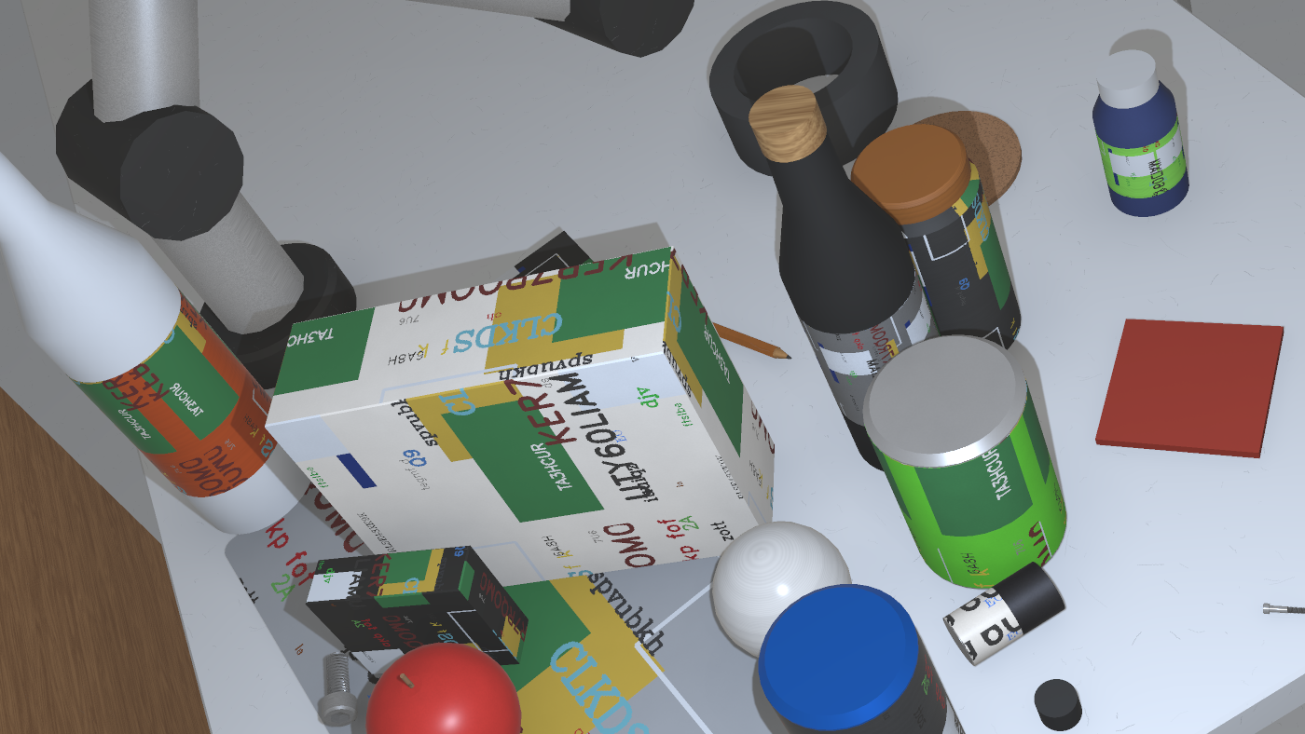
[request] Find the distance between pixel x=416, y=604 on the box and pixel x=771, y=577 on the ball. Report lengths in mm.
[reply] Approx. 186 mm
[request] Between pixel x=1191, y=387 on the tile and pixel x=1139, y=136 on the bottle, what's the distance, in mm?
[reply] Approx. 137 mm
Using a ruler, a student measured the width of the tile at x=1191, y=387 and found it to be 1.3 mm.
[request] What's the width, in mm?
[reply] Roughly 77 mm. The 1.3 mm figure must have the wrong number or unit.
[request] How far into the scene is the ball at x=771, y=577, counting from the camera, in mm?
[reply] Approx. 775 mm
